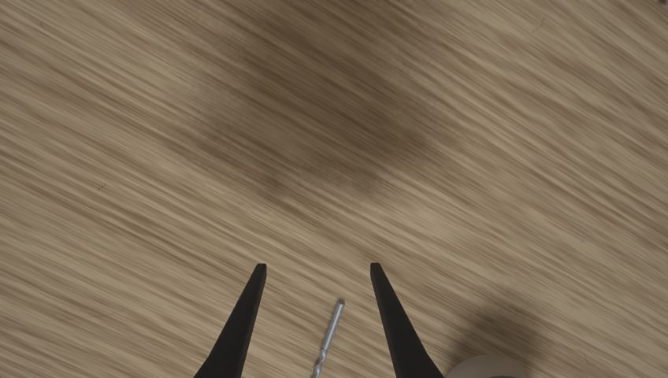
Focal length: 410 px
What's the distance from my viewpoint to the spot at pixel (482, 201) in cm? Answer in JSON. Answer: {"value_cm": 18}
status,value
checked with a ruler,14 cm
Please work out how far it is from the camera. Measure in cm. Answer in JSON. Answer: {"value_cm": 14}
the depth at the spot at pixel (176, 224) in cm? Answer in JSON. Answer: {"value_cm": 14}
